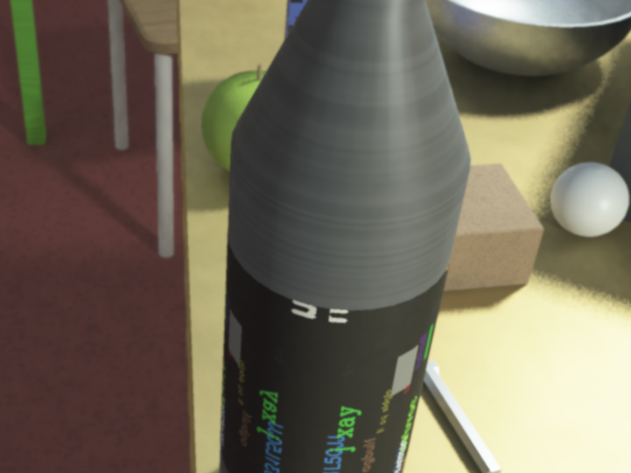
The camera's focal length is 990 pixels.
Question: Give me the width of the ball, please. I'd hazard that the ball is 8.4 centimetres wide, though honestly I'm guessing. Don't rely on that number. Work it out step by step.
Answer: Distance ≈ 56.3 cm
Edge pixels: (550, 199), (628, 199)
Apparent size = 628 − 550 = 78 px
Real size = distance × apparent size / focal length = 56.3 × 78 / 990 = 4.4 cm
